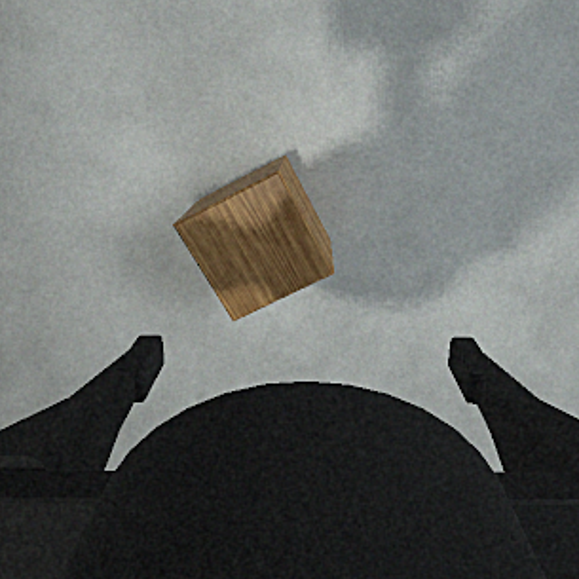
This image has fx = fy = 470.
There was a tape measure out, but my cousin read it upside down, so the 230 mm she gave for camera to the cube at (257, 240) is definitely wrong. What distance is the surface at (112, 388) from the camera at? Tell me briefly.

Estimated at 107 mm.

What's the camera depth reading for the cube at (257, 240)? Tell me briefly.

Roughly 190 mm.

